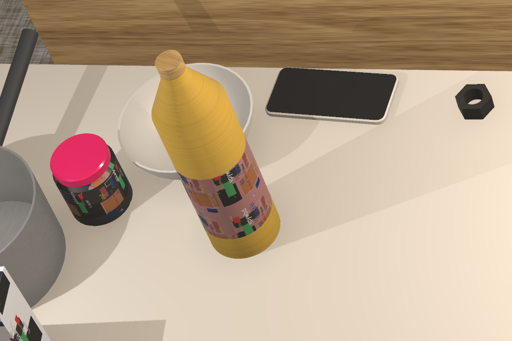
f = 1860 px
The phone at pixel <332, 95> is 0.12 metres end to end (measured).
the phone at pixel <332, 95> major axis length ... 0.12 metres
